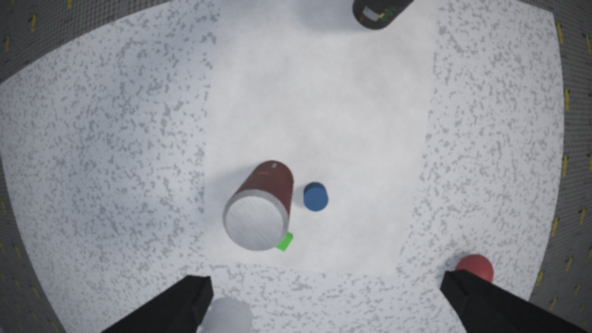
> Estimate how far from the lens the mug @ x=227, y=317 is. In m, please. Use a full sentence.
The camera depth at the mug @ x=227, y=317 is 0.327 m.
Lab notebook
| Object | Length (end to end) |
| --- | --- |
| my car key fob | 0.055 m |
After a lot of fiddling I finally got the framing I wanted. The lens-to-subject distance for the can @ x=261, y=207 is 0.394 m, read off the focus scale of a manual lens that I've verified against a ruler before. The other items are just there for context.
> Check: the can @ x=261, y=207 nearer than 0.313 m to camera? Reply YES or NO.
NO
